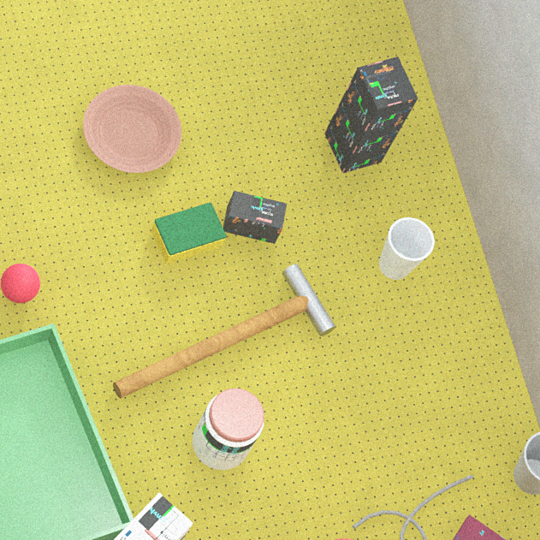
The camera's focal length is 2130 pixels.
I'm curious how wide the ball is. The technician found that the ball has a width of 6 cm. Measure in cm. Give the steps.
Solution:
Actual size = 6.0 cm (from the question)
There's nothing to calculate: the width is 6.0 cm.
